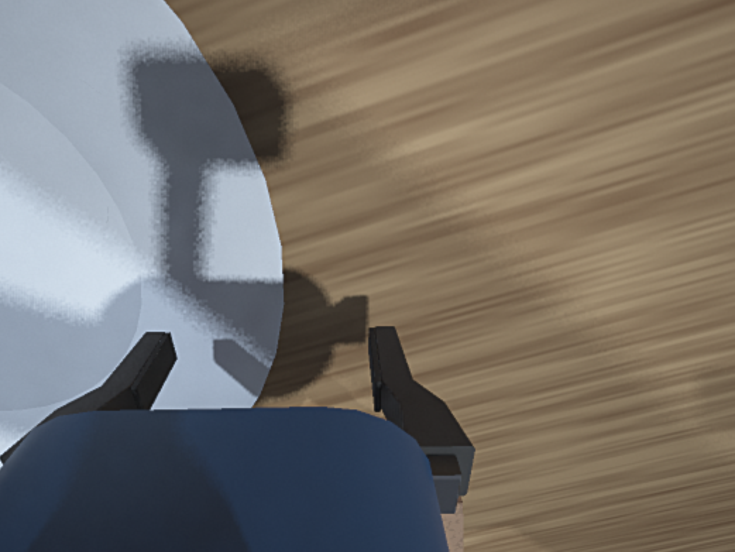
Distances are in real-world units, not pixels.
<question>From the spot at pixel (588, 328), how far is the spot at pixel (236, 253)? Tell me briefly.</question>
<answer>Just about 0.149 metres.</answer>
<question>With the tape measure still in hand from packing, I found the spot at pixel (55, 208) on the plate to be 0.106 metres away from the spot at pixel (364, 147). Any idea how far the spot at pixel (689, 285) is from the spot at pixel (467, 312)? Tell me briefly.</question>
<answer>I get 0.09 metres.</answer>
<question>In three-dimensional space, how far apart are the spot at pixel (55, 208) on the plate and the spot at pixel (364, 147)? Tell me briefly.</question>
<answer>It comes to 0.106 metres.</answer>
